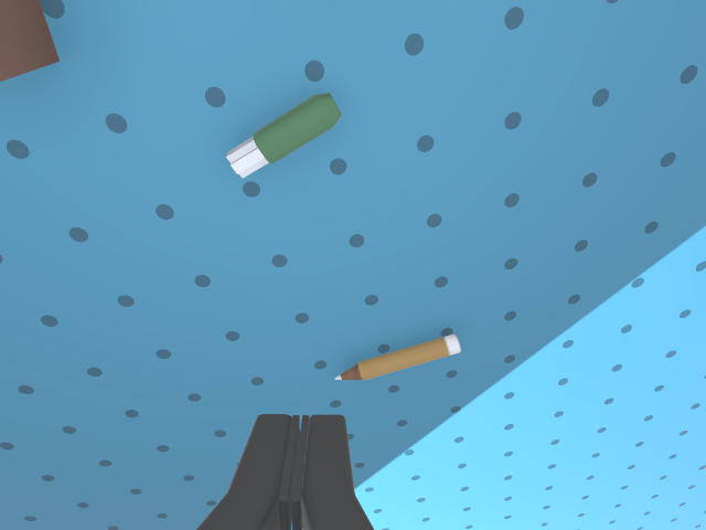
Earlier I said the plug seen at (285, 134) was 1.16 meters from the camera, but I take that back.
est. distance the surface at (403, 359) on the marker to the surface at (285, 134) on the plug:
0.16 meters
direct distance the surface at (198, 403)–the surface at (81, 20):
0.22 meters
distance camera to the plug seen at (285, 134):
0.17 meters
